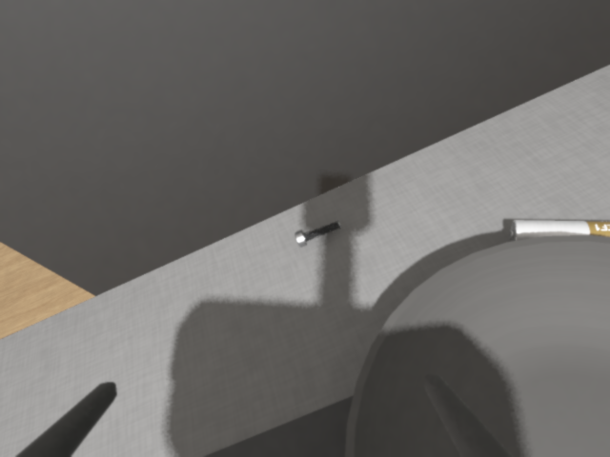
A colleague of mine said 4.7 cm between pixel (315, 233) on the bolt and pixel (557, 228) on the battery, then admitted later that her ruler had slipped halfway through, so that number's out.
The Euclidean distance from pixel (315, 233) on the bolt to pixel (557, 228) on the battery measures 11.6 cm.
